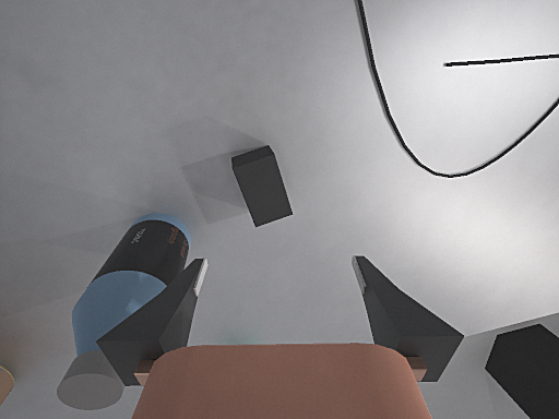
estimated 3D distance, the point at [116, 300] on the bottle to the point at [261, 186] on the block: 132 millimeters
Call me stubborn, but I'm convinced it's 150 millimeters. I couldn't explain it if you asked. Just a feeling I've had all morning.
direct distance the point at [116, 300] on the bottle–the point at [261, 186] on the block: 132 millimeters
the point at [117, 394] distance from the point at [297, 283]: 219 millimeters
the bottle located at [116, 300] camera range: 158 millimeters
